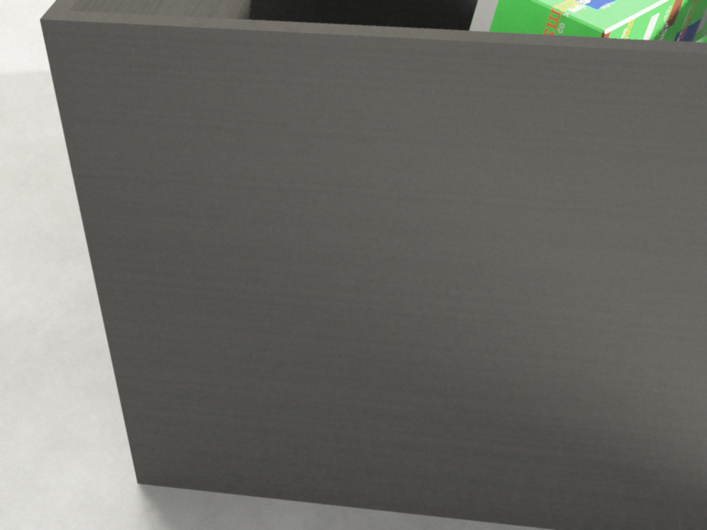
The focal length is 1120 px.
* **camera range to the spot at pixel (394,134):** 36 cm
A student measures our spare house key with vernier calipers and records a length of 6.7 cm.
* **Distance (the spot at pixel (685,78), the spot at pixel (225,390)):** 21.5 cm
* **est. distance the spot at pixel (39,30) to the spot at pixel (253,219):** 52.5 cm
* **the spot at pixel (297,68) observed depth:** 35.1 cm
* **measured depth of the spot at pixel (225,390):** 44.5 cm
